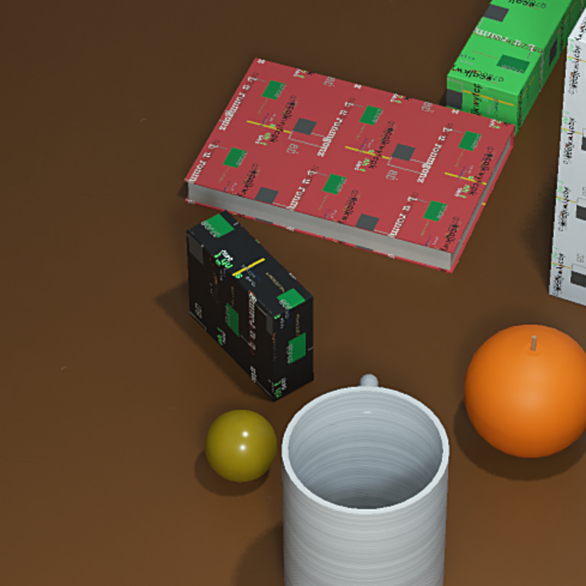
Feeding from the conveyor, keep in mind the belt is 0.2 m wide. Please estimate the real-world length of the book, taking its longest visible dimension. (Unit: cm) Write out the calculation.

Distance from the camera ≈ 189.3 cm
Edge pixels: (215, 127), (487, 200)
Apparent size = √((487 − 215)² + (200 − 127)²) = 282 px
Focal length ≈ 3110 px
Physical size = distance from the camera × apparent size ÷ focal length = 189.3 × 282 ÷ 3110 = 17.2 cm
